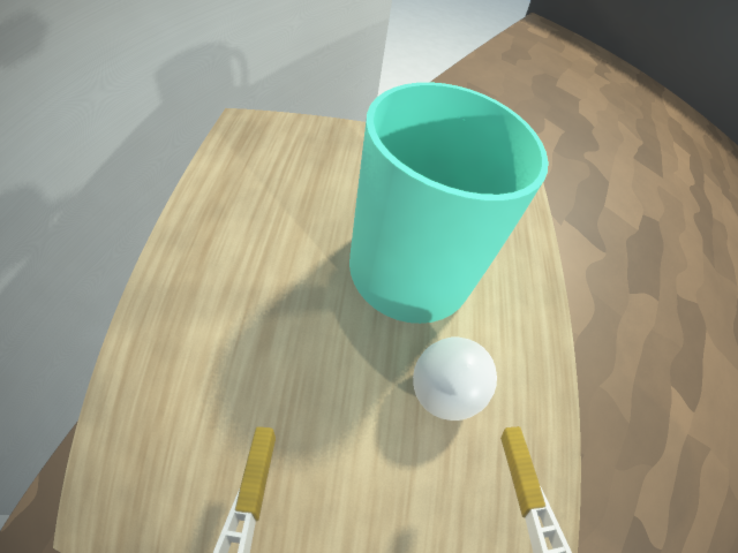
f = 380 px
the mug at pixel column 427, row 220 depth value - 5.7 in.
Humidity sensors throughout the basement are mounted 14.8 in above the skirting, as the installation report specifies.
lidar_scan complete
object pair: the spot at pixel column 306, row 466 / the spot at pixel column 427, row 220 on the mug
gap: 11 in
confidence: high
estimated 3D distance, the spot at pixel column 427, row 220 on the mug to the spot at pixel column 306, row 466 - 11 in.
